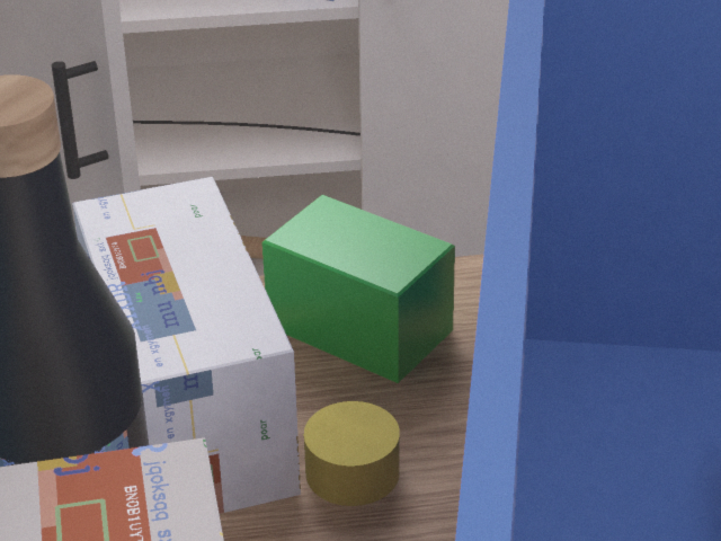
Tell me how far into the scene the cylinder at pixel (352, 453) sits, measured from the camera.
Approximately 25.9 in
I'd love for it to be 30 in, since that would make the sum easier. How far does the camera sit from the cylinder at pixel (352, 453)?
Approximately 25.9 in
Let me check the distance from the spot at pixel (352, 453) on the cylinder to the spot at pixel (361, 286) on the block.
Approximately 3.3 in
